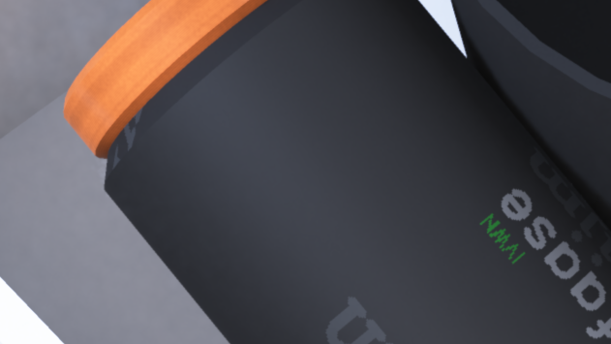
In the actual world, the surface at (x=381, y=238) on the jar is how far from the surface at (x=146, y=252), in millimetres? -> About 175 mm
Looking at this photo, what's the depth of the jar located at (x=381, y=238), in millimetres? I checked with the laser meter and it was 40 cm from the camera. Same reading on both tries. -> 400 mm
